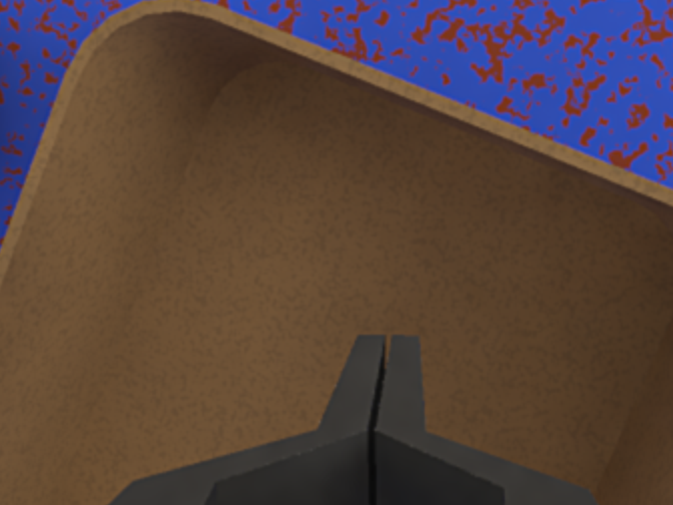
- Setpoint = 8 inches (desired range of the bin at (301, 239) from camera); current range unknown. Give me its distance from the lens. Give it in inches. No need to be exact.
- 11 inches
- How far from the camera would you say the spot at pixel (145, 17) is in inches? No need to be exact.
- 8 inches
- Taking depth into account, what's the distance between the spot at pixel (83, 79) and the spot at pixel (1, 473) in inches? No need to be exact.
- 5 inches
